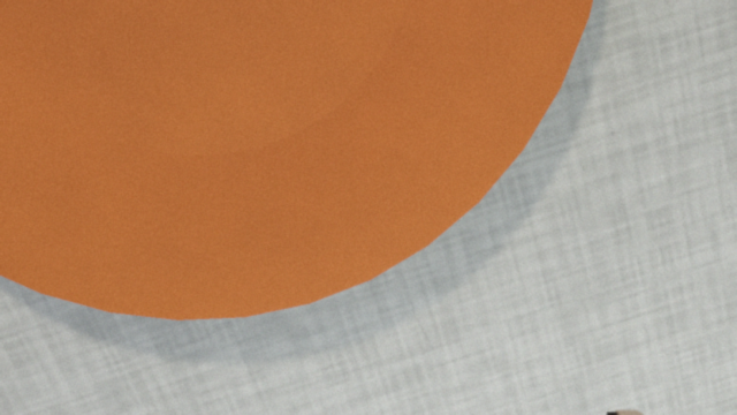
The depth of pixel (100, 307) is 6.6 in.
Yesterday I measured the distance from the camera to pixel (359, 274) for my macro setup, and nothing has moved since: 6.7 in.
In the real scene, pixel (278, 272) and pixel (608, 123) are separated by 5.2 in, point to point.
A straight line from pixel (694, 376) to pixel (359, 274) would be 6 in long.
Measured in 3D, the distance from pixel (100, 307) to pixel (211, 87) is 3.3 in.
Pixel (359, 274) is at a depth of 6.7 in.
